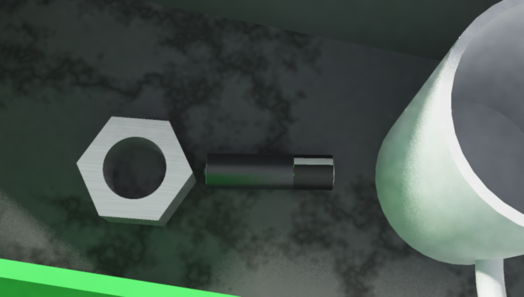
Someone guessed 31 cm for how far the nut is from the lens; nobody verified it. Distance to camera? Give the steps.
True size: about 3.8 cm
Endpoints: (89, 193), (182, 151)
Apparent size = sqrt((182 - 89)^2 + (193 - 151)^2) = 102 px
Focal length: about 760 px
Distance = focal length * true size / apparent size = 760 * 3.8 / 102 = 28.3 cm
